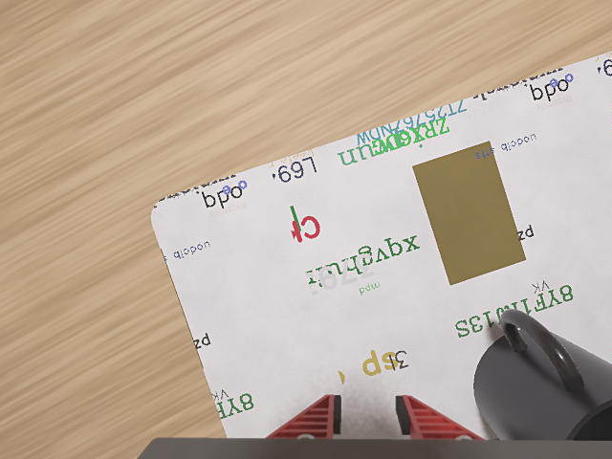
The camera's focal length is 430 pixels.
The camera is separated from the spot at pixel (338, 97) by 31 centimeters.
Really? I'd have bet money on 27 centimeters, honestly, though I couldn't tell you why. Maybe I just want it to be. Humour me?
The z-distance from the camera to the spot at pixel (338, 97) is 31 centimeters.
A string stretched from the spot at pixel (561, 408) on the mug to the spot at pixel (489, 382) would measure 8 centimeters.
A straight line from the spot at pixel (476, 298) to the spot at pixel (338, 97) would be 18 centimeters long.
